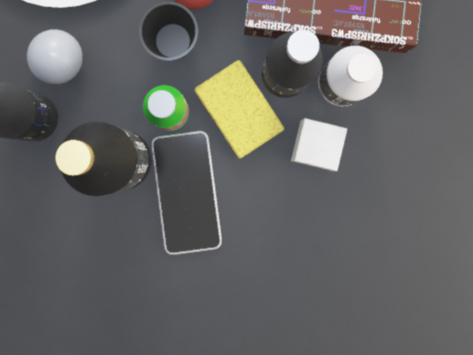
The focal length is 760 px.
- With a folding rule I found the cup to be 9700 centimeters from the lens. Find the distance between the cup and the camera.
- I think there's been a mix-up: it looks like 96.3 centimeters, not 9700 centimeters.
